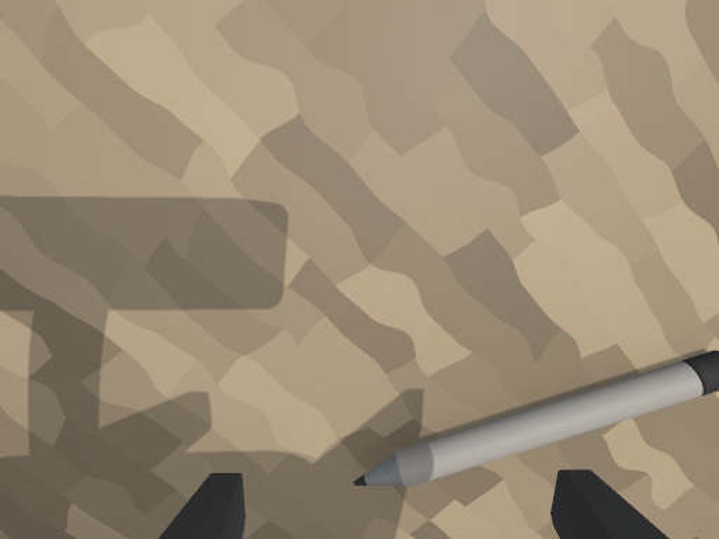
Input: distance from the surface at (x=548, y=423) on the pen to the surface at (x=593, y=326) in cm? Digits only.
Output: 3.1
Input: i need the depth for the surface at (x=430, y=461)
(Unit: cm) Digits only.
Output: 13
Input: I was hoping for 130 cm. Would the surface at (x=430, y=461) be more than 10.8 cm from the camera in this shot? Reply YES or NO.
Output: YES.
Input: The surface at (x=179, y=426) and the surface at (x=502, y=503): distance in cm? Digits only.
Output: 10.7
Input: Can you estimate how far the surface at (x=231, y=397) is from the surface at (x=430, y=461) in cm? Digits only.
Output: 6.1
